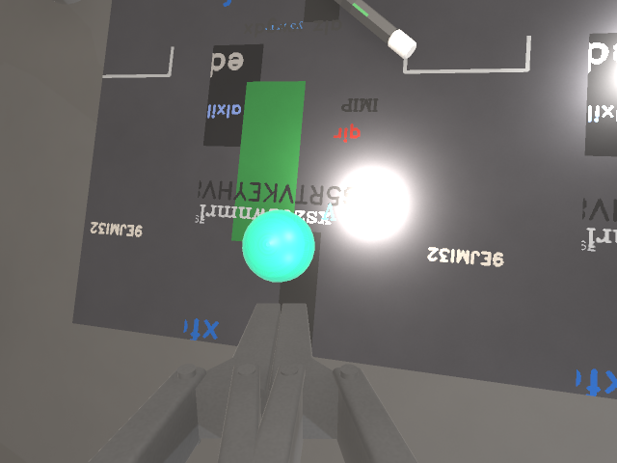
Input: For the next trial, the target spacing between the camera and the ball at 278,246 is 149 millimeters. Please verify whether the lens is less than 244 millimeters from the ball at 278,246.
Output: yes
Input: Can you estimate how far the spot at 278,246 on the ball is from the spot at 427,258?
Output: 86 millimeters
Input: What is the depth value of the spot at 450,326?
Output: 206 millimeters
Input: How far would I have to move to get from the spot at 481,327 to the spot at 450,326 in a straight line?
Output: 16 millimeters
